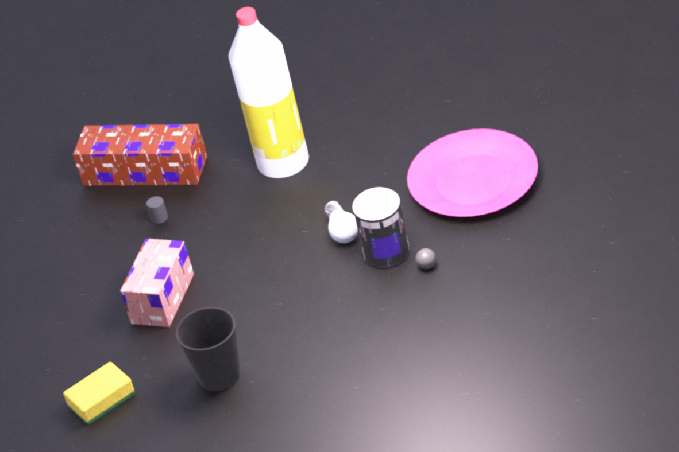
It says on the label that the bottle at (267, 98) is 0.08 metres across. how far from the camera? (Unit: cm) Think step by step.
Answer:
True span ≈ 8.0 cm (from the question)
Edges: (239, 98), (291, 85)
Span in pixels = √((291 − 239)² + (98 − 85)²) = 54 px
Focal length ≈ 2270 px
Depth = focal length × true span ÷ span in pixels = 2270 × 8.0 ÷ 54 = 336.3 cm
